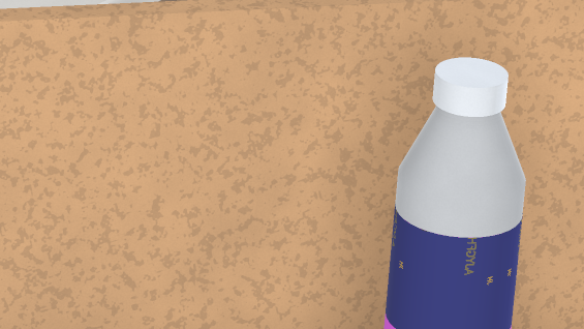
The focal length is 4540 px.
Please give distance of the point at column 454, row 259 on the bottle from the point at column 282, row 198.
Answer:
8 centimeters
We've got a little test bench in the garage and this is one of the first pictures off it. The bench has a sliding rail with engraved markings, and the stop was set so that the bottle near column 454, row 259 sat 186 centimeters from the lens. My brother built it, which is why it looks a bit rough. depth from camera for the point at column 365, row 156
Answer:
190 centimeters
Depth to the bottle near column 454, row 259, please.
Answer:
186 centimeters
